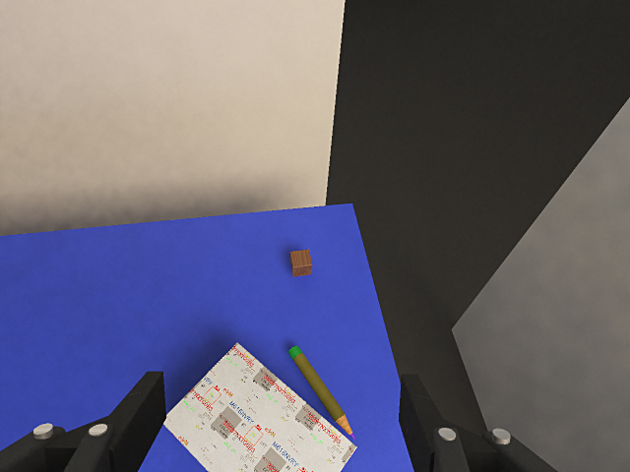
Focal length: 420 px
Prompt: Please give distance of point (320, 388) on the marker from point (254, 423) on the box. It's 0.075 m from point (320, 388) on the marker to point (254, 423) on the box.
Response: 0.075 m

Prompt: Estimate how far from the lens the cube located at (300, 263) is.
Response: ~0.446 m

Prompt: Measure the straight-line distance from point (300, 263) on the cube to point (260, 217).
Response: ~0.093 m

